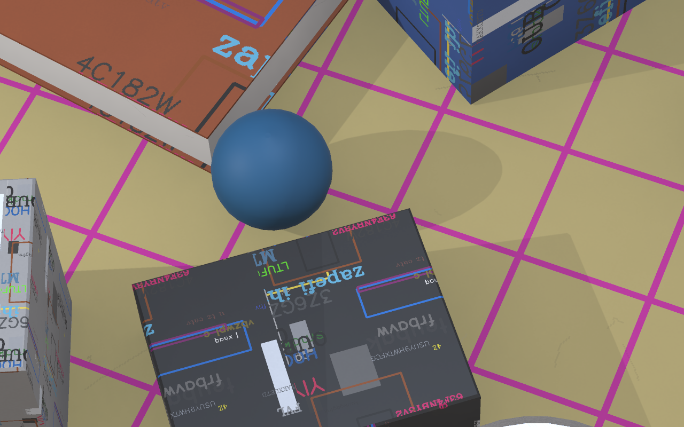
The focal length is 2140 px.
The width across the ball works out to 0.039 metres.
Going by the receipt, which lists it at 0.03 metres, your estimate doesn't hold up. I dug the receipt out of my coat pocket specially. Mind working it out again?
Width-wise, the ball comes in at 0.03 metres.
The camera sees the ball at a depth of 0.523 metres.
